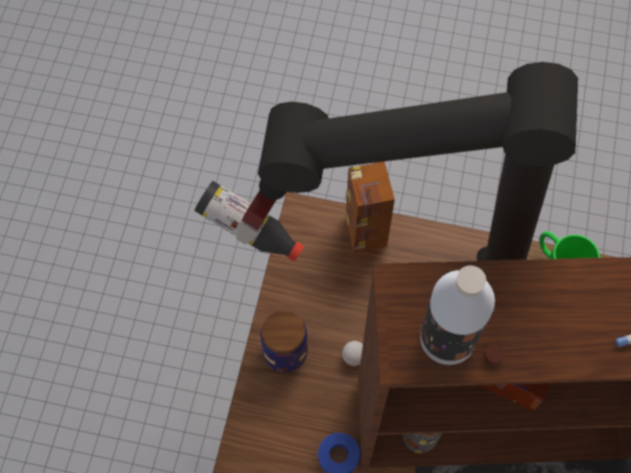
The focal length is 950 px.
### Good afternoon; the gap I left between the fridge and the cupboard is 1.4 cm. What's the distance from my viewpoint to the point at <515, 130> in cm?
105.1

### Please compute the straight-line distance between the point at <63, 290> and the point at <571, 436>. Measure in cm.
153

